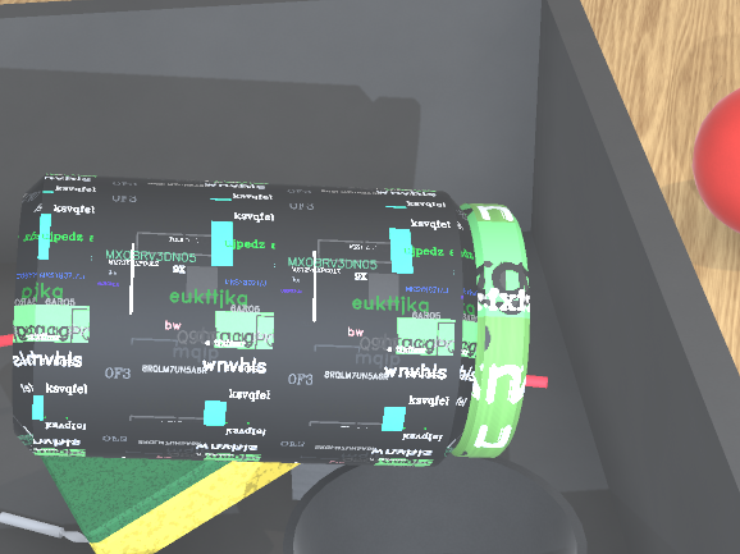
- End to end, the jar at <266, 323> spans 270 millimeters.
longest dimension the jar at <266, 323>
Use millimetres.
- 270 mm
